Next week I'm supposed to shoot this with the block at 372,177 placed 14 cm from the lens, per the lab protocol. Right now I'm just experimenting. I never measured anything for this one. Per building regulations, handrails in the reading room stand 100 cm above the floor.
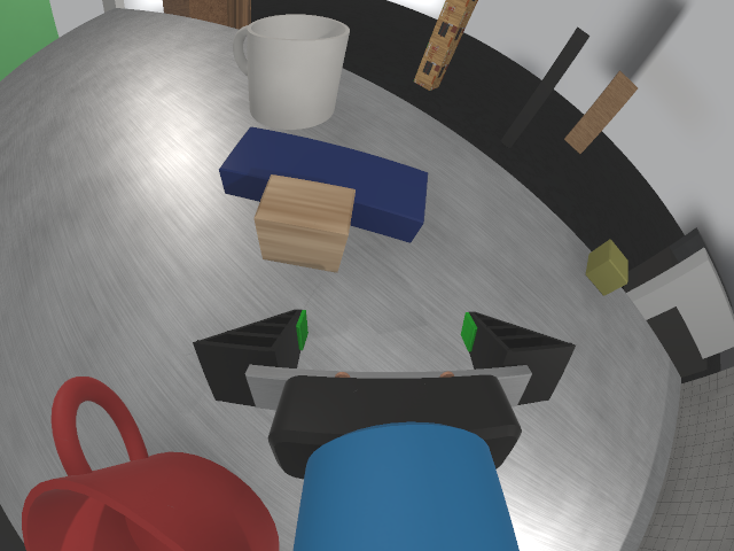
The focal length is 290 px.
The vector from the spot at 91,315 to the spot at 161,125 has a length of 17.1 cm.
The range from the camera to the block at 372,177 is 16.6 cm.
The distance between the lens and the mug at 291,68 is 15.5 cm.
